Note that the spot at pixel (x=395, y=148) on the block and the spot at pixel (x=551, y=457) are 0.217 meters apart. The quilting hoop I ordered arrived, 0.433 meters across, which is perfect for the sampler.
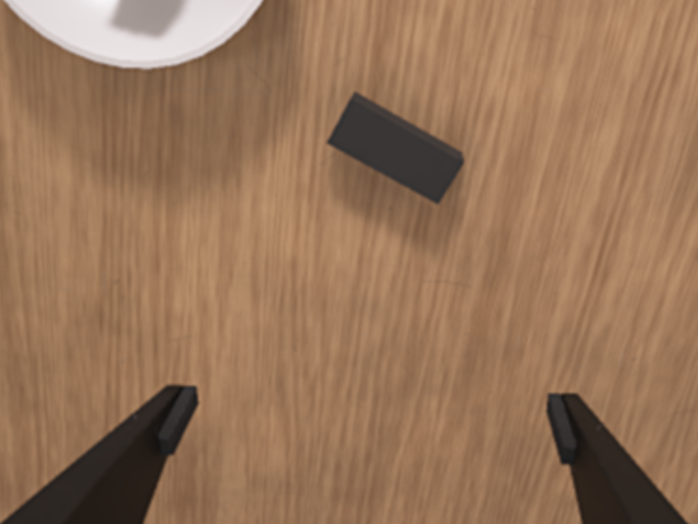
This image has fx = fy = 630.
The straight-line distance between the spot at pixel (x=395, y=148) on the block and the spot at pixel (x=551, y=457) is 0.217 meters.
